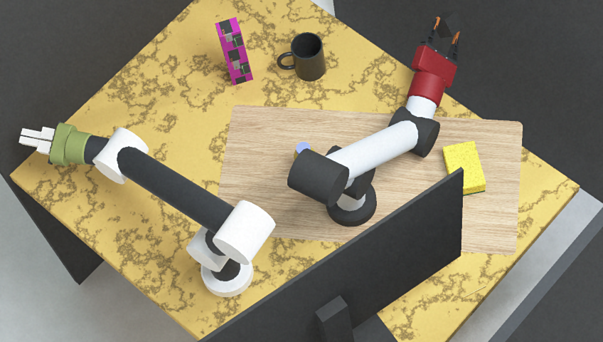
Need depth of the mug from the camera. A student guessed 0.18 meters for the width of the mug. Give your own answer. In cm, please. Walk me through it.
True size ~ 8.6 cm
Endpoints: (291, 47), (325, 65)
Size in the image = sqrt((325 - 291)**2 + (65 - 47)**2) = 38 px
Focal length ~ 1240 px
Distance from the camera = focal length * true size / size in the image = 1240 * 8.6 / 38 = 280.6 cm
